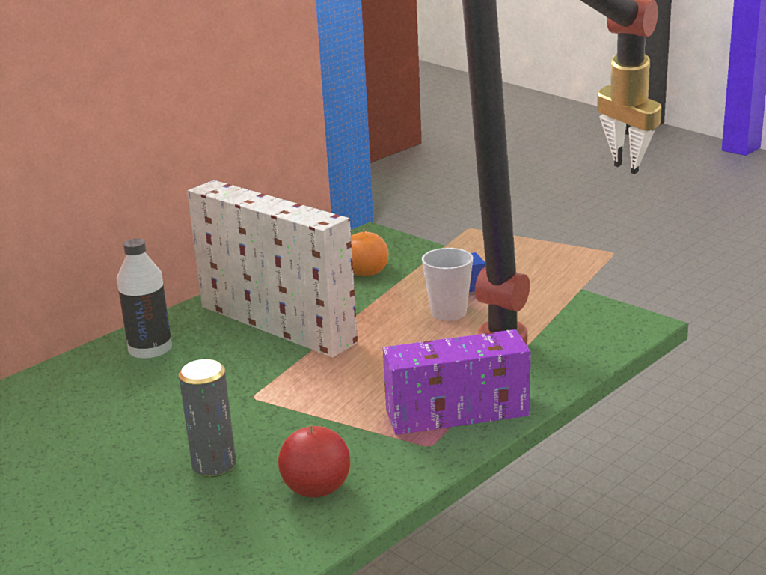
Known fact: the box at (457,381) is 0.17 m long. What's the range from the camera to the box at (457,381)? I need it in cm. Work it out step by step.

Actual size = 17.0 cm (given)
Edges: (385, 391), (529, 372)
Size in the image = sqrt((529 - 385)^2 + (391 - 372)^2) = 145 px
Focal length ≈ 1130 px
Depth = focal length * actual size / size in the image = 1130 * 17.0 / 145 = 132.5 cm
